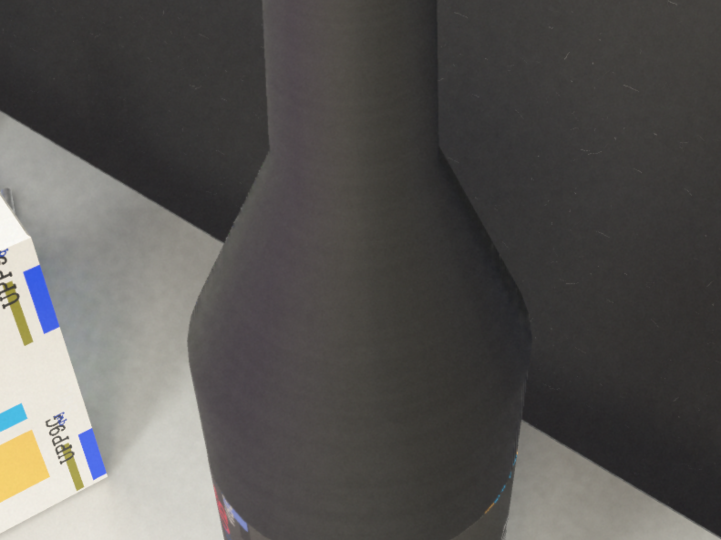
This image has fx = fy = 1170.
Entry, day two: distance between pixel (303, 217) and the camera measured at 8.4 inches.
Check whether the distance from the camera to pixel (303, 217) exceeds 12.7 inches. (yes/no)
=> No
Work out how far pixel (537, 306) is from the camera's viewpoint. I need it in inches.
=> 25 inches
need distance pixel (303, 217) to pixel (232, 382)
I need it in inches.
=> 1.7 inches
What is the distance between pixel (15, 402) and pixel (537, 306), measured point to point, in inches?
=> 12.6 inches
